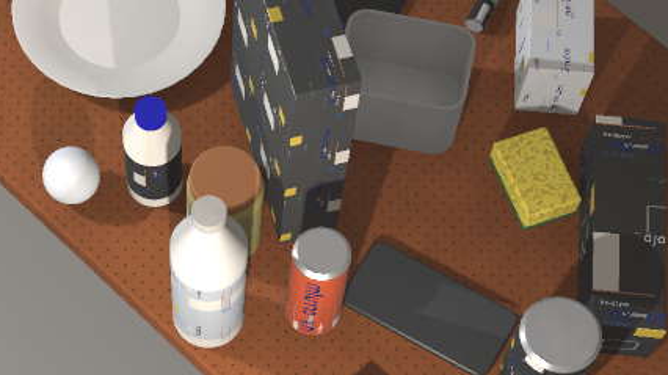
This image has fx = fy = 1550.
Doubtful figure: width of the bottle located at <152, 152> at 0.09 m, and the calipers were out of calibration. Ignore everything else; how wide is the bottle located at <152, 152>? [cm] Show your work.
Distance ≈ 146.7 cm
Edges: (124, 151), (181, 151)
Apparent span = 181 − 124 = 57 px
True span = distance × apparent span / focal length = 146.7 × 57 / 1550 = 5.4 cm
